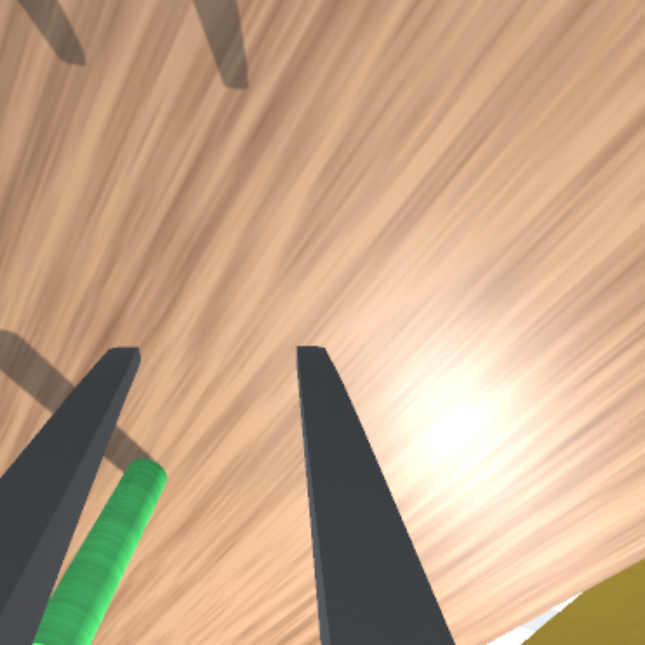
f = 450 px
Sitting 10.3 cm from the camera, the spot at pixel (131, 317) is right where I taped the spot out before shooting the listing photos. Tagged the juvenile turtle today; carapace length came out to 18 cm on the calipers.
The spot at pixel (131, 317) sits 10.3 cm from the camera.
